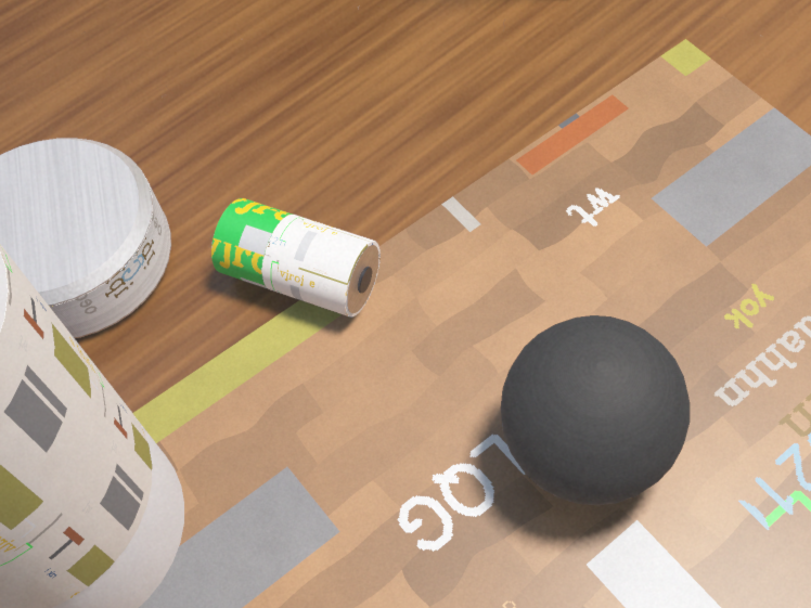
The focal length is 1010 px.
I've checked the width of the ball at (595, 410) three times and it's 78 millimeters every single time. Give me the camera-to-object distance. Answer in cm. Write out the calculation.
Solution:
Real span ≈ 7.8 cm (from the question)
Edges: (528, 343), (662, 477)
Span in the image = √((662 − 528)² + (477 − 343)²) = 190 px
Distance from the camera = focal length × real span / span in the image = 1010 × 7.8 / 190 = 41.5 cm
